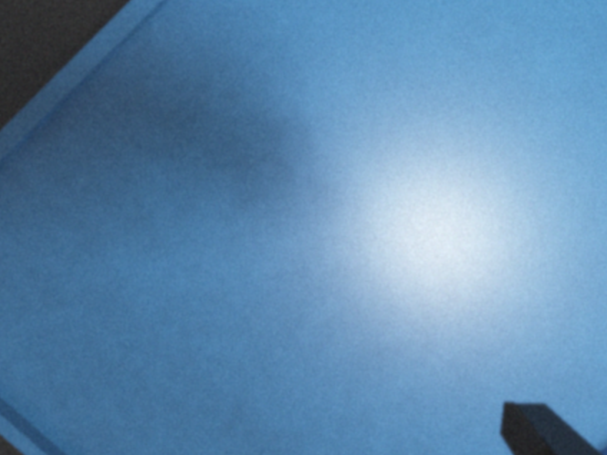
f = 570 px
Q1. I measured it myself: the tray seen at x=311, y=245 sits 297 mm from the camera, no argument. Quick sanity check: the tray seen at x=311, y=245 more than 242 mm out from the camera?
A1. Yes.

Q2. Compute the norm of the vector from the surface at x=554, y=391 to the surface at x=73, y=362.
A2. 269 mm.

